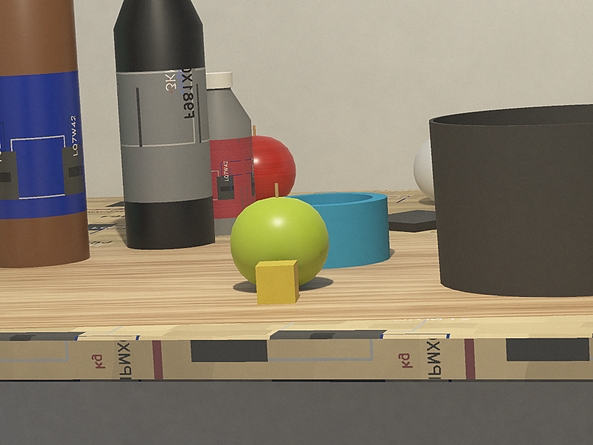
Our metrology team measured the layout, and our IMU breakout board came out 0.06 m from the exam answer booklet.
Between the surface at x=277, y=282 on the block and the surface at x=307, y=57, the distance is 0.78 m.
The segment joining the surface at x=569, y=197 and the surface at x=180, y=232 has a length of 0.47 m.
